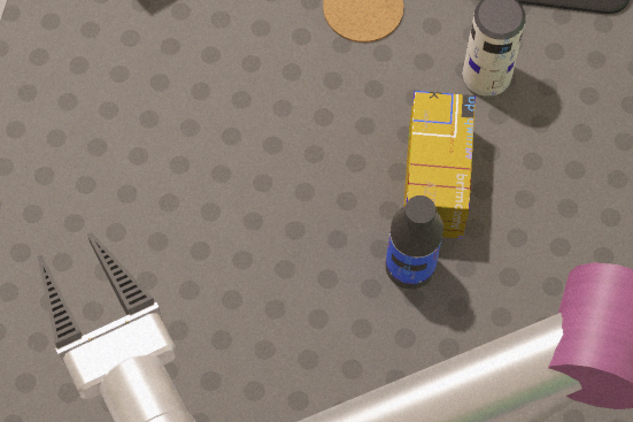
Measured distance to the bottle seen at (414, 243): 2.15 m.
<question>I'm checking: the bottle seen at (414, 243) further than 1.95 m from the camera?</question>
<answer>yes</answer>
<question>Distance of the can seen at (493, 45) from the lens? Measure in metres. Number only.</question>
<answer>2.25</answer>
